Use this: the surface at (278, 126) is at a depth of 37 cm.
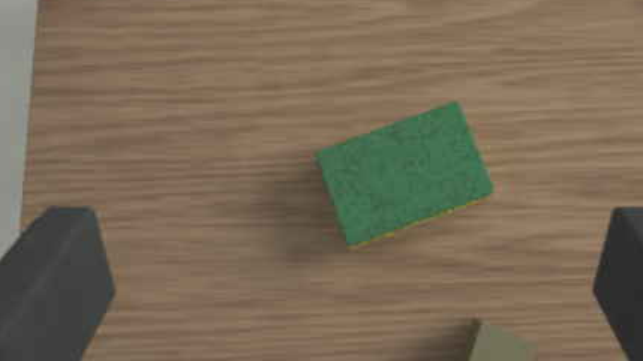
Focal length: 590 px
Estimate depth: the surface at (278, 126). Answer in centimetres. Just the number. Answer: 37
